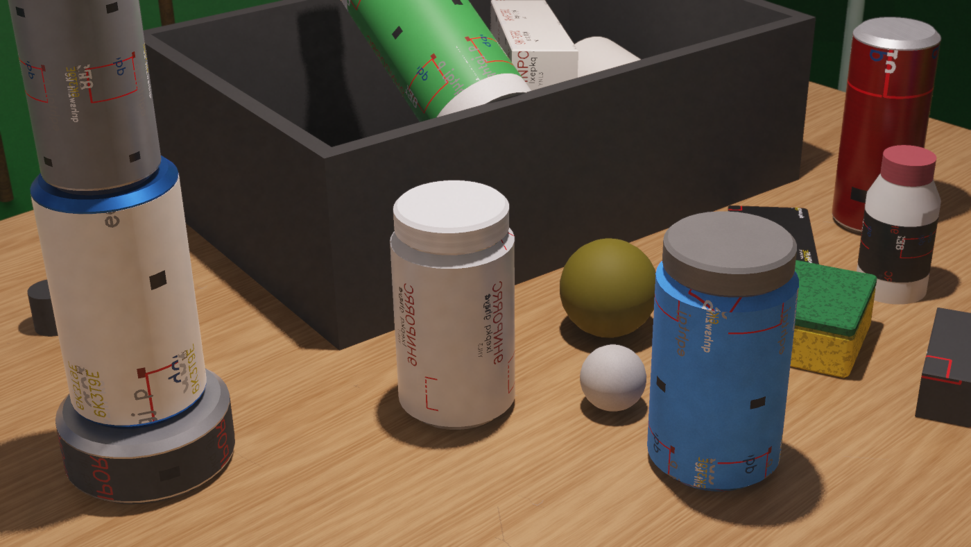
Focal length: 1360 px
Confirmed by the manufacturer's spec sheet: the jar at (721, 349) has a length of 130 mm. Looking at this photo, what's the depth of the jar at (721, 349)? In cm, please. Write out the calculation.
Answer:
Real span = 13.0 cm (given)
Opposite edges: (716, 491), (730, 211)
Span in the image = √((730 - 716)² + (491 - 211)²) = 280 px
Distance from the camera = focal length × real span / span in the image = 1360 × 13.0 / 280 = 63.1 cm
